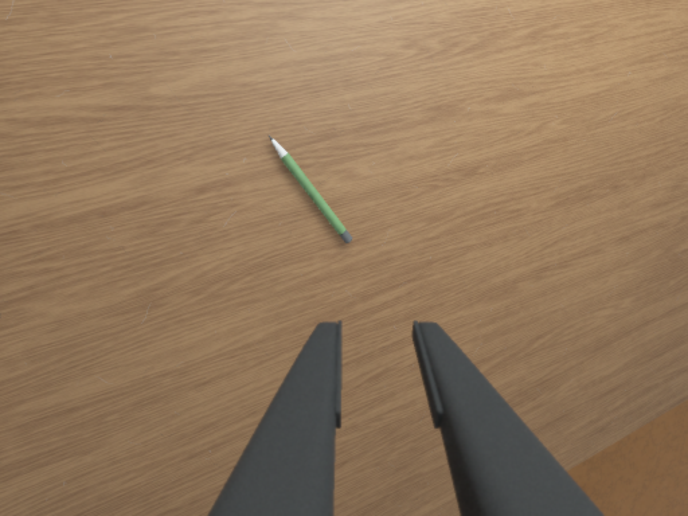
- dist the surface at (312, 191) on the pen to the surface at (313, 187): 0.3 cm
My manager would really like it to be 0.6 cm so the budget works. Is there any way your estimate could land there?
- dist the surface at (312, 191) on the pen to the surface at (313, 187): 0.3 cm
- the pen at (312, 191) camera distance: 23.8 cm
